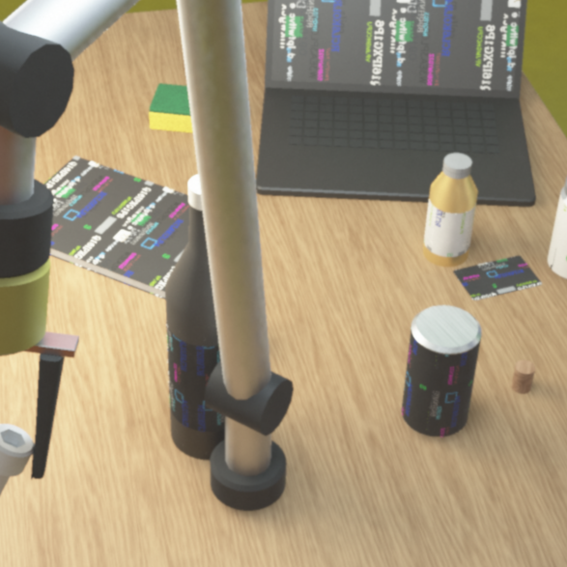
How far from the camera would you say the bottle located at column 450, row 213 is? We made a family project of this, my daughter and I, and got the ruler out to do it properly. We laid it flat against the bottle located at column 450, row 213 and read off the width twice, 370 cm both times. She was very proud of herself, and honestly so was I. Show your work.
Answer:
370 cm can't be right, so I'll go by the picture.
Real size ≈ 5.1 cm
Endpoints: (428, 207), (474, 213)
Apparent size = sqrt((474 - 428)^2 + (213 - 207)^2) = 46 px
Focal length ≈ 1340 px
Depth = focal length * real size / apparent size = 1340 * 5.1 / 46 = 148.6 cm
